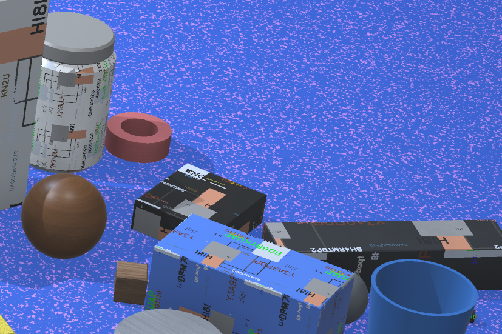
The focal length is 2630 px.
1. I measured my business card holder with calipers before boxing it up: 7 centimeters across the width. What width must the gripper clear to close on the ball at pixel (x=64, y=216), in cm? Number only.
7
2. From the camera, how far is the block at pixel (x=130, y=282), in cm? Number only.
200
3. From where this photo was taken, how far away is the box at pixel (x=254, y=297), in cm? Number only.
193
